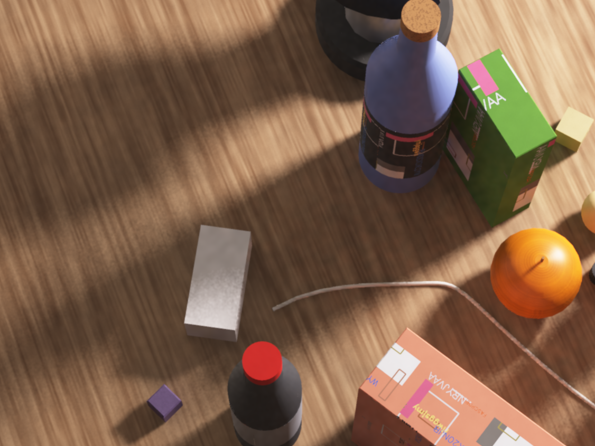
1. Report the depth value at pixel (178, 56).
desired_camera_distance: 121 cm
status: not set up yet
approximately 161 cm
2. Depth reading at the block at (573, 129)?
approximately 156 cm
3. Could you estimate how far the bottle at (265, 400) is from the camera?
approximately 133 cm
